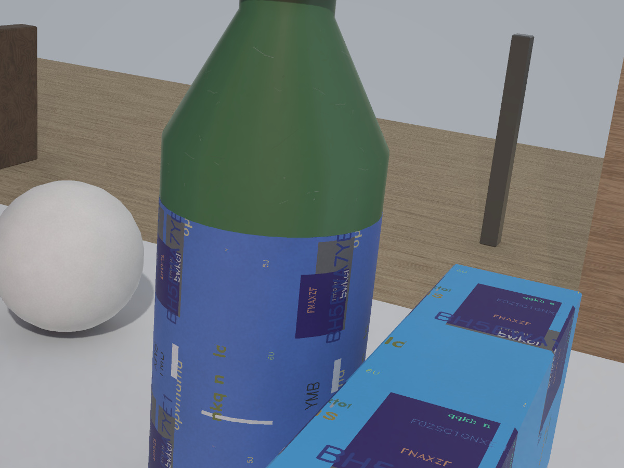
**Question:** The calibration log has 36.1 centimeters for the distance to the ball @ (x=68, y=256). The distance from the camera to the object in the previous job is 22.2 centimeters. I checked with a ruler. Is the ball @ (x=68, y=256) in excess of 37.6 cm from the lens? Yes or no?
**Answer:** No.

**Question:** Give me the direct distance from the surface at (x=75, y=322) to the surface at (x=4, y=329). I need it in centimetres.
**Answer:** 3.8

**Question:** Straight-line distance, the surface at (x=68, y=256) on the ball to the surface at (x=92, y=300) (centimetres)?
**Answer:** 2.1

